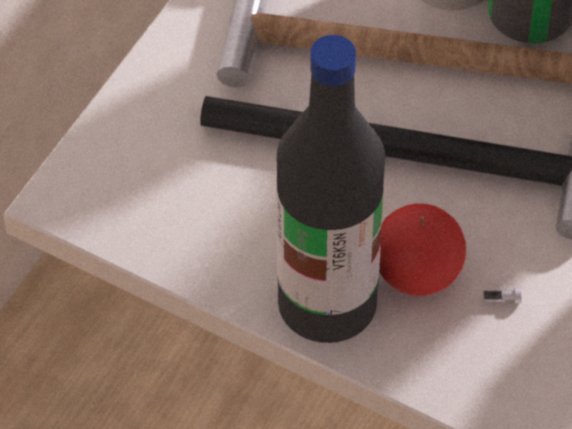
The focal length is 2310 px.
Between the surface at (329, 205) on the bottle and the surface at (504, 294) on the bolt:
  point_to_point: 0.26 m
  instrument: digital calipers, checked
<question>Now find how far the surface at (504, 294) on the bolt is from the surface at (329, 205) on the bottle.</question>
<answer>The stated value is 0.26 m.</answer>
